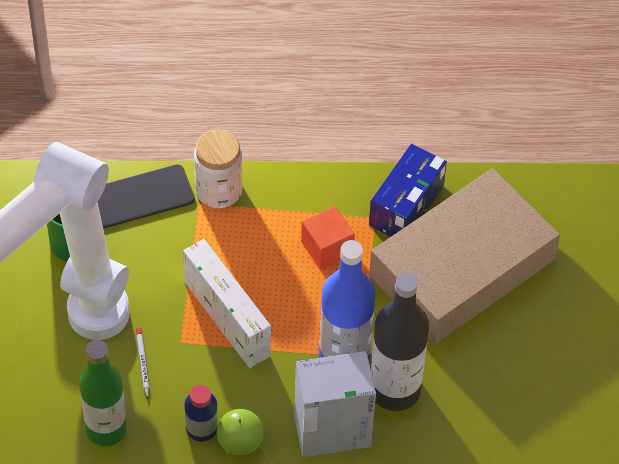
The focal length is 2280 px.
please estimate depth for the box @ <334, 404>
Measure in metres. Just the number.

3.17

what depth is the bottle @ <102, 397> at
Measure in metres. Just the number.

3.18

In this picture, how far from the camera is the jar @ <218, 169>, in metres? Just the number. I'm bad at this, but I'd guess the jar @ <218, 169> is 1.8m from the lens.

3.43

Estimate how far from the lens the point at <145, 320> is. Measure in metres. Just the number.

3.41

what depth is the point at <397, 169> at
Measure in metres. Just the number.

3.48

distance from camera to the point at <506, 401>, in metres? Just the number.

3.35

